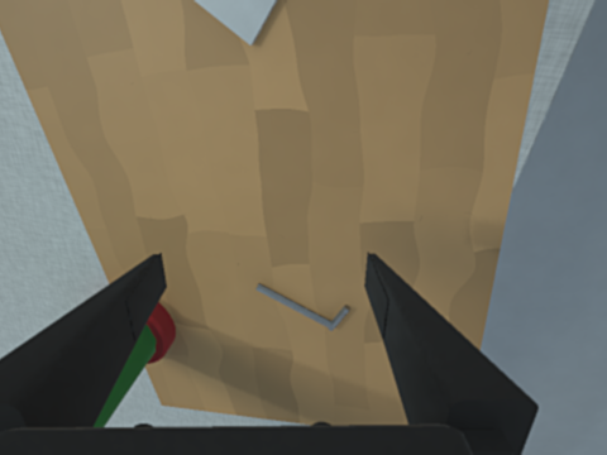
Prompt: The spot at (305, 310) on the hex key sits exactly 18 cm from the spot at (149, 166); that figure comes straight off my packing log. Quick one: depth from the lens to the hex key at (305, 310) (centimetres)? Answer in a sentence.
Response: The distance from the camera to the hex key at (305, 310) is 32.3 cm.

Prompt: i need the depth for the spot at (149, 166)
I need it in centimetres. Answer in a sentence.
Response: Measured from the camera, the spot at (149, 166) is 28.5 cm away.

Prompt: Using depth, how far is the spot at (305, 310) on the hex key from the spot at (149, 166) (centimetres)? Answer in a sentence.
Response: Measured point to point, the spot at (305, 310) on the hex key and the spot at (149, 166) are 18 cm apart.

